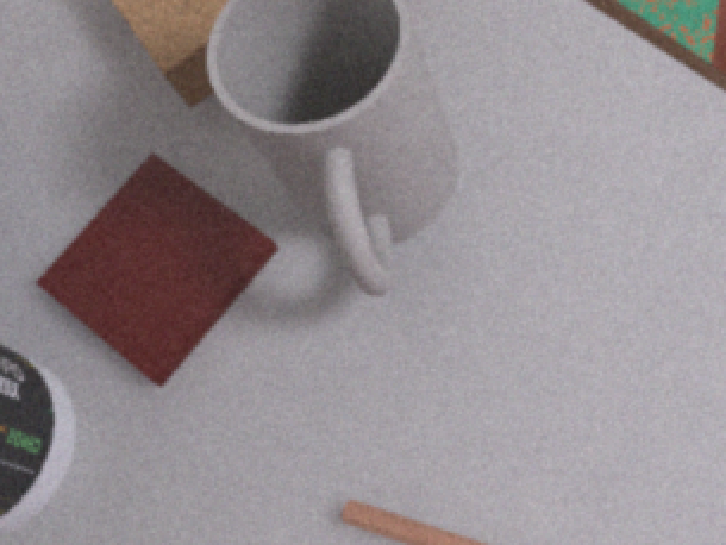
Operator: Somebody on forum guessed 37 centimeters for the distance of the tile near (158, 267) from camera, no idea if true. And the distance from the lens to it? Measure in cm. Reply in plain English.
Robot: Roughly 40 centimeters.
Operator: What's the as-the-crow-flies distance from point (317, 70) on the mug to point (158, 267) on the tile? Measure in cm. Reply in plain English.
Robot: roughly 10 centimeters
